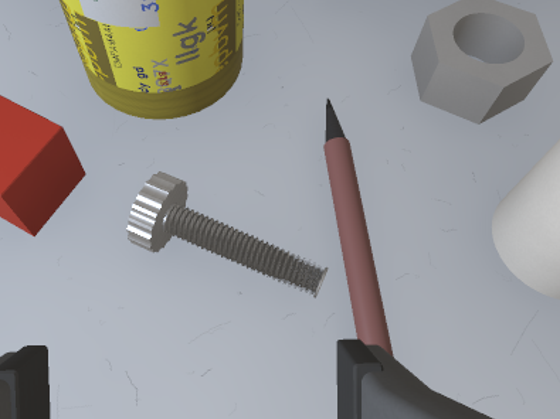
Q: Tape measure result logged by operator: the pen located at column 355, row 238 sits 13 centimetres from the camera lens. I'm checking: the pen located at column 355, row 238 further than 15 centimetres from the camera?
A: no
